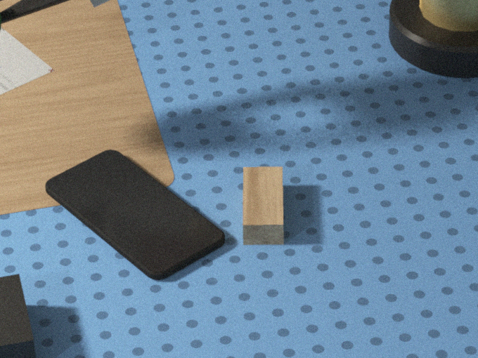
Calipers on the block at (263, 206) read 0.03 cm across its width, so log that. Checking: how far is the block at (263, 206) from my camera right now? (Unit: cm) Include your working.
0.03 cm can't be right, so I'll go by the picture.
True size ≈ 3.2 cm
Edges: (243, 205), (282, 205)
Size in pixels = 282 - 243 = 39 px
Focal length ≈ 1840 px
Depth = focal length × true size / size in pixels = 1840 × 3.2 / 39 = 151.0 cm
